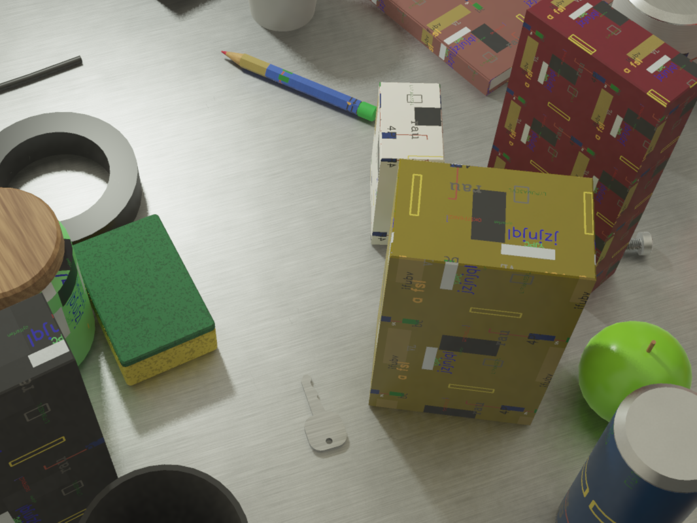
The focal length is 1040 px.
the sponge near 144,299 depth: 63 cm
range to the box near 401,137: 62 cm
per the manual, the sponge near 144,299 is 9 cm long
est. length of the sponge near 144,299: 9 cm
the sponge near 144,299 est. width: 6 cm
